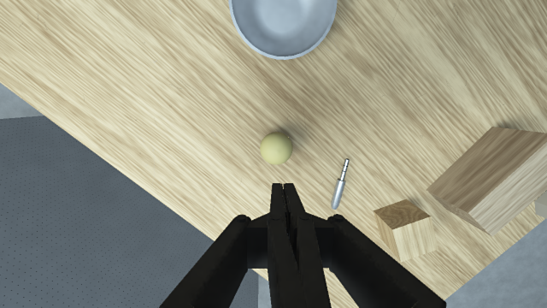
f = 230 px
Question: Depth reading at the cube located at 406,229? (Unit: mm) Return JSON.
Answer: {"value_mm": 278}

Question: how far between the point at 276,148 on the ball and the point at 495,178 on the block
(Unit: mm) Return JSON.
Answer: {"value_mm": 248}

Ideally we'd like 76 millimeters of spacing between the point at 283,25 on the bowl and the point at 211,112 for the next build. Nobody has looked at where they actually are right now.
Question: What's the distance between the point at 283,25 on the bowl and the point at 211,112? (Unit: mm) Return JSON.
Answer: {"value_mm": 131}

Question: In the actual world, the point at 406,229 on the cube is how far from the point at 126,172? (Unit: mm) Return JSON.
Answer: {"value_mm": 359}

